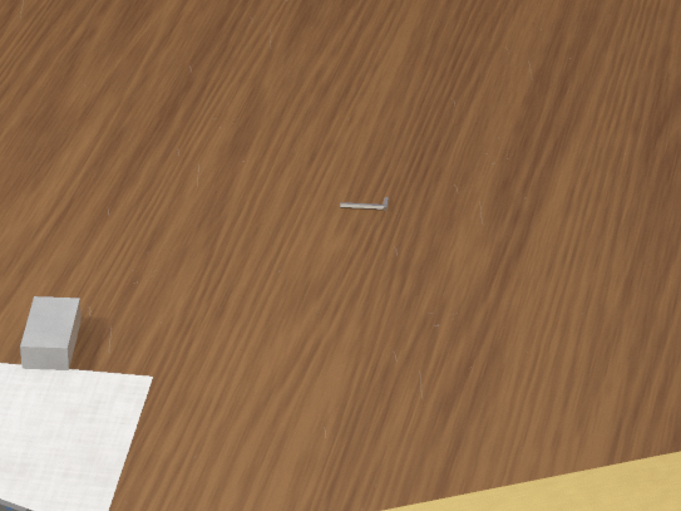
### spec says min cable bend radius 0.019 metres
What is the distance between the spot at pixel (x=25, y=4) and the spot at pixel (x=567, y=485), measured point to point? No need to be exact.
0.8 metres

